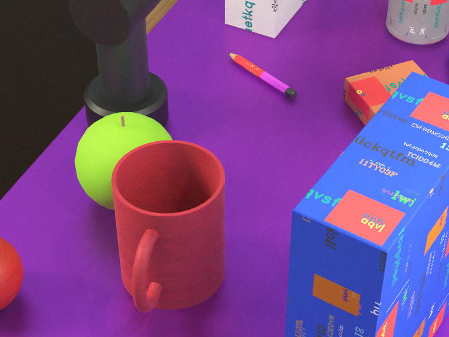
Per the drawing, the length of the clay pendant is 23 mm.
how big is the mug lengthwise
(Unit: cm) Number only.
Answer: 12.7
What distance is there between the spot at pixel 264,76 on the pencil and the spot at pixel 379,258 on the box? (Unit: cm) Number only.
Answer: 45.7
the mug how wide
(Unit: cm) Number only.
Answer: 7.7
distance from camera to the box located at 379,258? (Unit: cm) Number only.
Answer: 54.7
